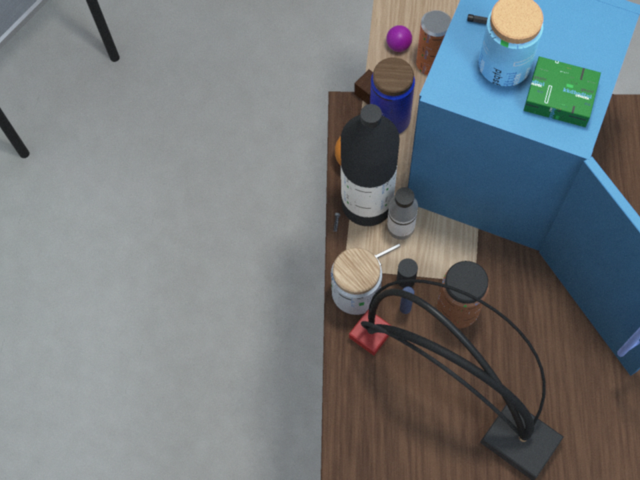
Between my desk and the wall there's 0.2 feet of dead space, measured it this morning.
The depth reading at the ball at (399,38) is 5.8 feet.
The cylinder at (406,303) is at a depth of 5.2 feet.
